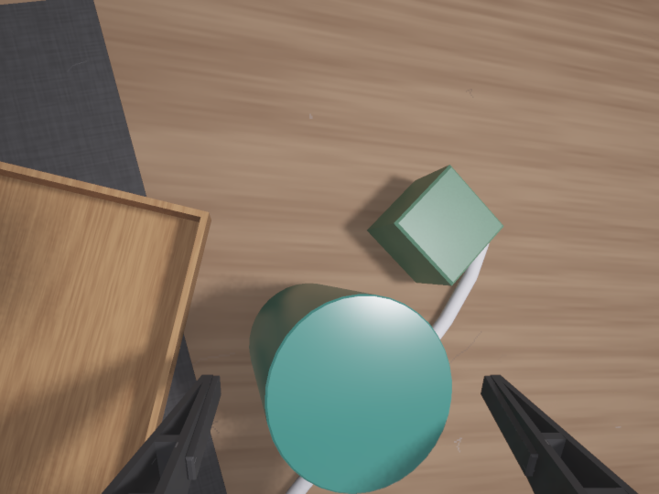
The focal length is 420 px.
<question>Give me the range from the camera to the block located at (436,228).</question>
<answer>162 millimeters.</answer>
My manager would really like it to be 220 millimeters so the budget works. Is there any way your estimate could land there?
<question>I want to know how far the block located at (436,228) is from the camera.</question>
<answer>162 millimeters.</answer>
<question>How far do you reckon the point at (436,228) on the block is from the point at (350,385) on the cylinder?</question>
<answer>78 millimeters.</answer>
